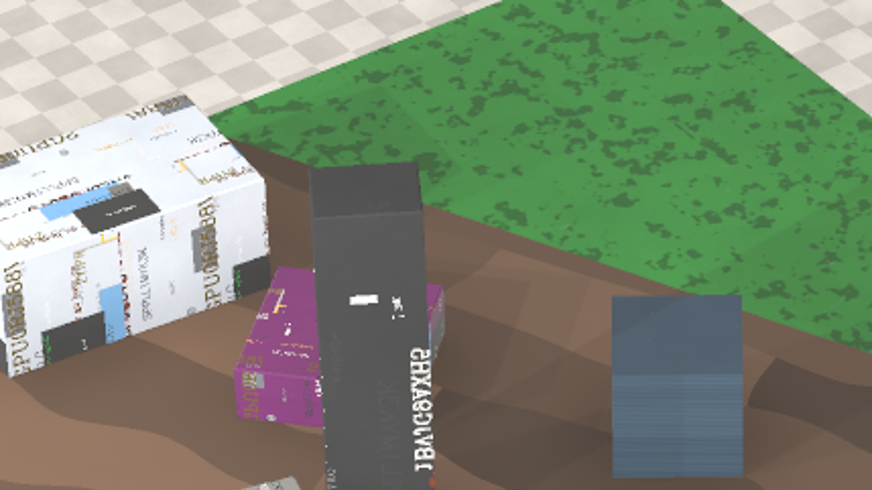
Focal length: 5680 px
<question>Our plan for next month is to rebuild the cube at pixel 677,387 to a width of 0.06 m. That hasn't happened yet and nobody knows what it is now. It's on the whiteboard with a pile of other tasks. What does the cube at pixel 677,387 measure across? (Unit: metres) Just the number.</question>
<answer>0.05</answer>
